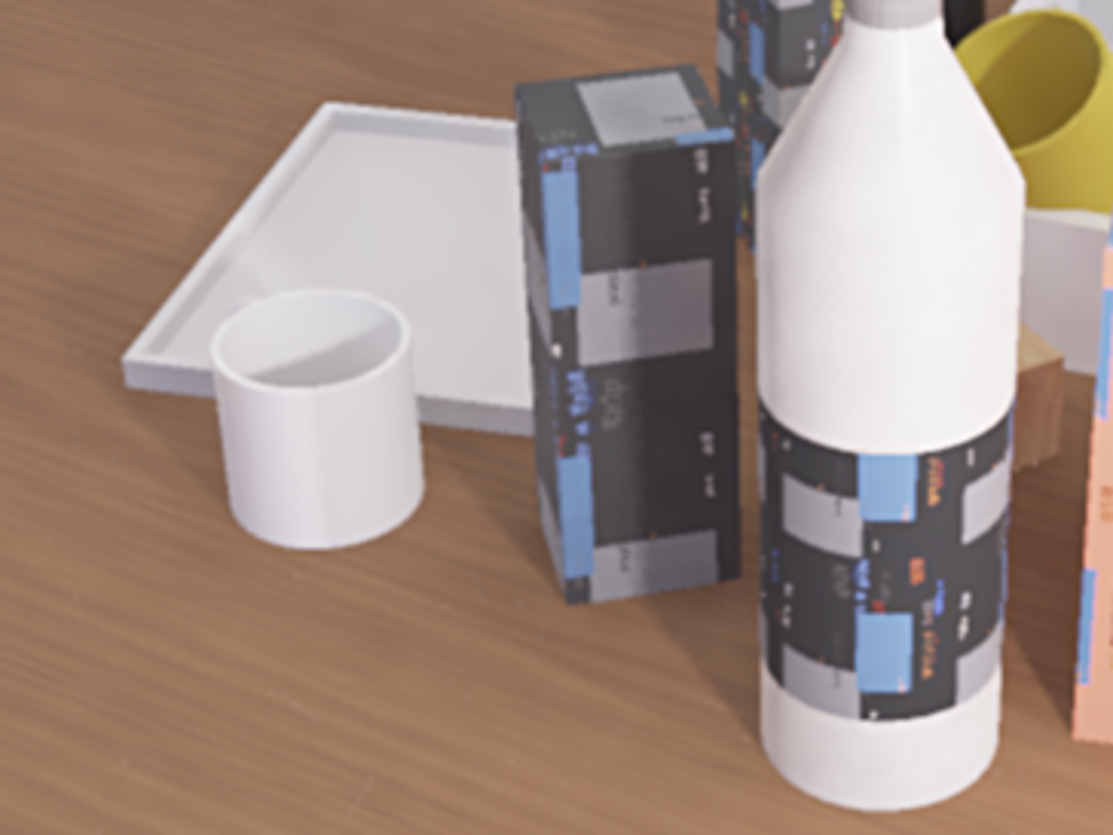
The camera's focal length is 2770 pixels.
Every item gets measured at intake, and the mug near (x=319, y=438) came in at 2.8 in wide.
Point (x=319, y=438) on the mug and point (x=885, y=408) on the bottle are 10.8 in apart.
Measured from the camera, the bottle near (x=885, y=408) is 33.1 in away.
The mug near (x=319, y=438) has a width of 2.8 in.
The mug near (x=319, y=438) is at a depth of 40.3 in.
